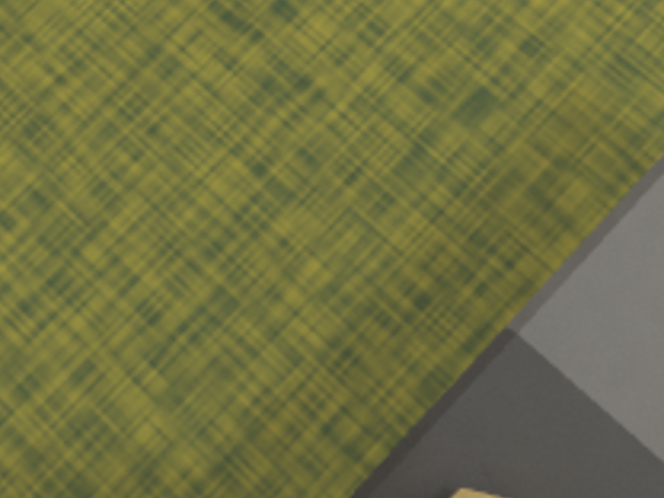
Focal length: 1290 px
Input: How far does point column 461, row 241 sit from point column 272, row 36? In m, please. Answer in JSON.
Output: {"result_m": 0.193}
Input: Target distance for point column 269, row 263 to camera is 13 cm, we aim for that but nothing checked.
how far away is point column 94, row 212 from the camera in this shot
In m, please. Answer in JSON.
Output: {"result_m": 0.859}
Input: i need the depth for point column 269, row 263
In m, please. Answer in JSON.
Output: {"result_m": 0.829}
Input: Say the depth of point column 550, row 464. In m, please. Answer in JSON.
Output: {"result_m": 0.146}
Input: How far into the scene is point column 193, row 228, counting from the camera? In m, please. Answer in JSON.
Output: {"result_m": 0.844}
